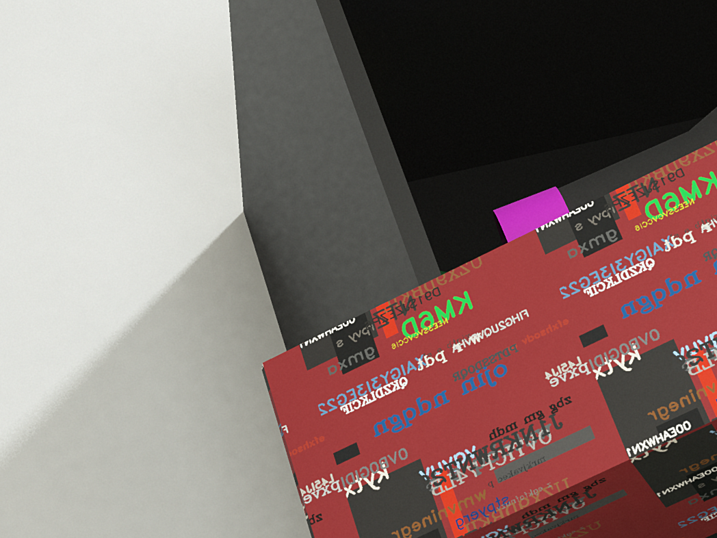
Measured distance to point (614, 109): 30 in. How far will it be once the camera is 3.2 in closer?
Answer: That would be 26.8 in.
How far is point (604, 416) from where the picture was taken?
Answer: The distance between the lens and point (604, 416) is 15.6 in.
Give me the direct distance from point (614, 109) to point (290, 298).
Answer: As the crow flies, point (614, 109) to point (290, 298) is 6.3 in.
